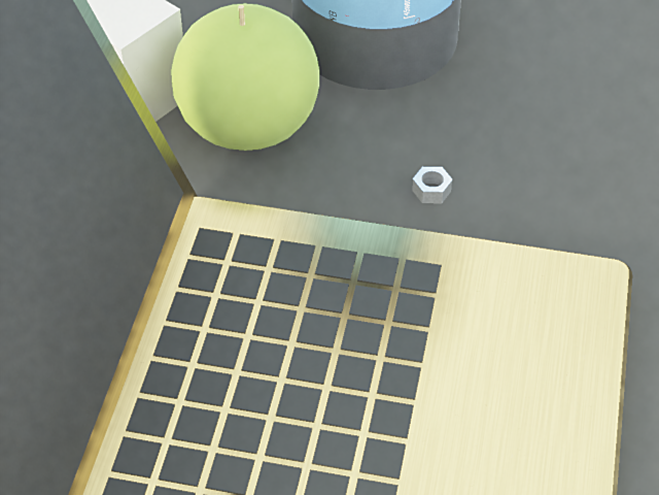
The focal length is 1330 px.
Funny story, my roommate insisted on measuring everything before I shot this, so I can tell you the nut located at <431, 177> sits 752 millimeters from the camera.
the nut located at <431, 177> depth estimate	752 millimeters
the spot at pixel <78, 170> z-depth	623 millimeters
